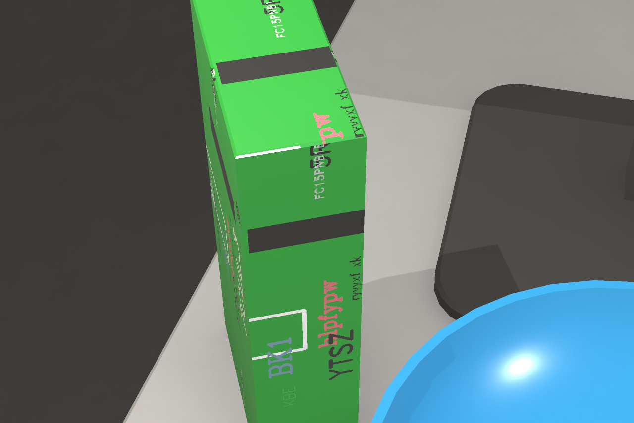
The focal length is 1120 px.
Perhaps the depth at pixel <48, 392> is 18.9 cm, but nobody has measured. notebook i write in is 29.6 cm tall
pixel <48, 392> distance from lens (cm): 140.9
